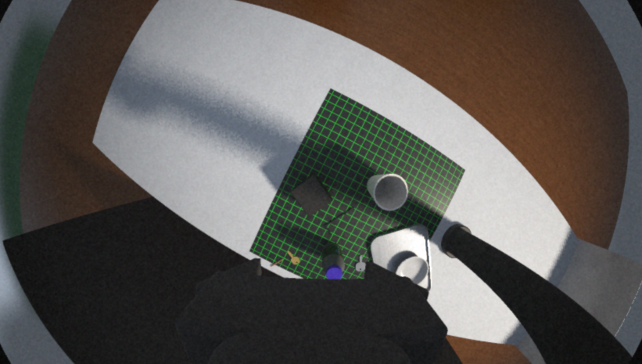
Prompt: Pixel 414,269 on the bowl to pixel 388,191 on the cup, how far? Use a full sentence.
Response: Pixel 414,269 on the bowl and pixel 388,191 on the cup are 22.2cm apart.

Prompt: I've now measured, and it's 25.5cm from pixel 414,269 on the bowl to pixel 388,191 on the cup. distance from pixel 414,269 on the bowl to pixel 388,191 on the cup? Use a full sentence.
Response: Going straight from pixel 414,269 on the bowl to pixel 388,191 on the cup covers 25.5cm.

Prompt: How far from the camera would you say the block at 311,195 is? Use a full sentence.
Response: Relative to the camera, the block at 311,195 sits at a depth of 46.5cm.

